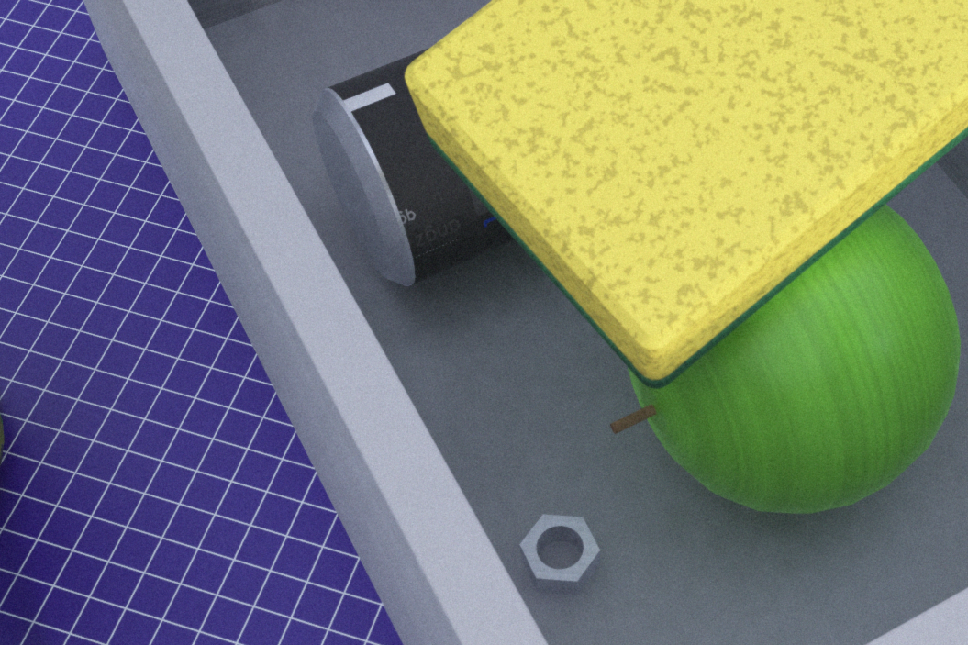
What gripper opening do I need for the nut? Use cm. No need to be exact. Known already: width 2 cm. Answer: 2 cm
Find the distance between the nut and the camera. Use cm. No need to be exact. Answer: 37 cm
